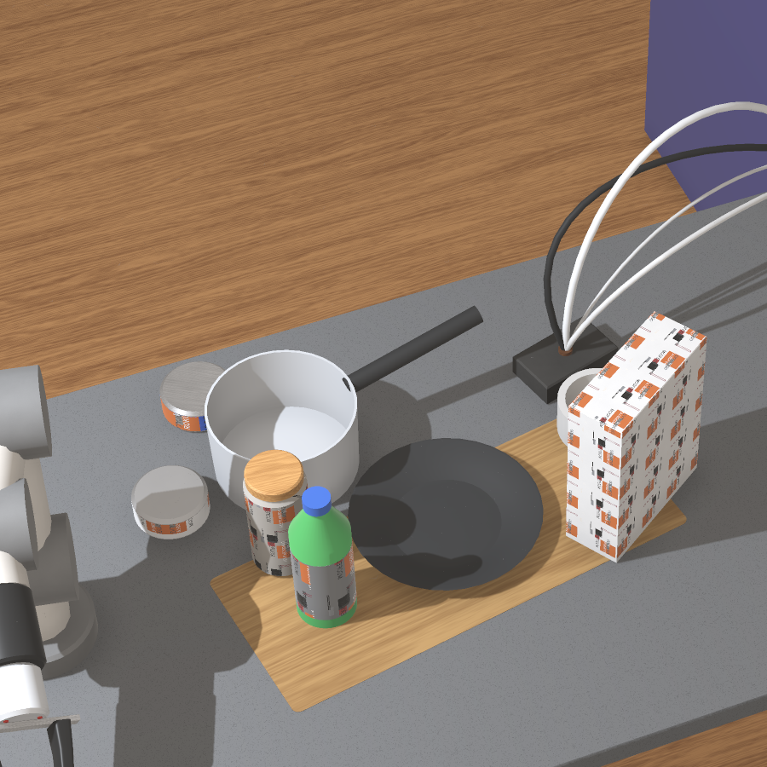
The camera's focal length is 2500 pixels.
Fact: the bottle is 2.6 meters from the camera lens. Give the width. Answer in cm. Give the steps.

Distance from the camera ≈ 260.0 cm (your figure)
Edges: (291, 560), (353, 554)
Size in pixels = √((353 - 291)² + (560 - 554)²) = 62 px
Real size = distance from the camera · size in pixels / focal length = 260.0 · 62 / 2500 = 6.4 cm
